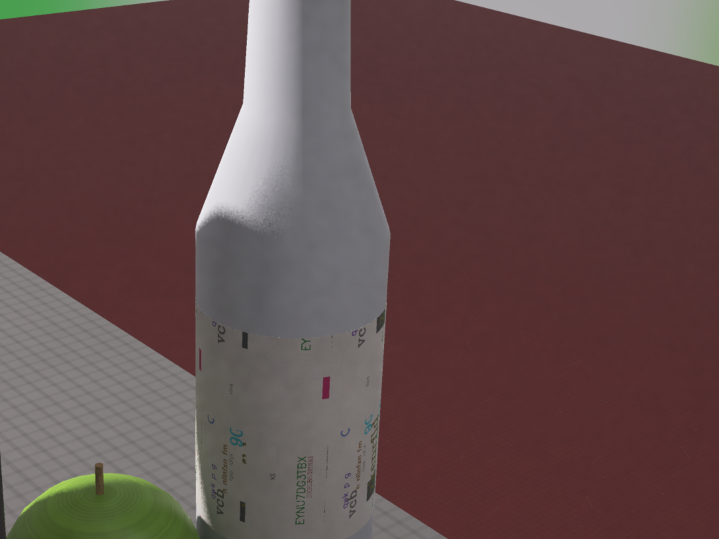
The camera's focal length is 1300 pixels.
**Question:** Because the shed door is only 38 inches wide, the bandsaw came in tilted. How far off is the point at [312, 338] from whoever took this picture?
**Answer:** Close to 15.2 inches.

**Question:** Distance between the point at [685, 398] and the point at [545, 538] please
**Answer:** It comes to 23.3 inches.

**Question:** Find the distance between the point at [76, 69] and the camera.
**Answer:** I'd say 179.3 inches.

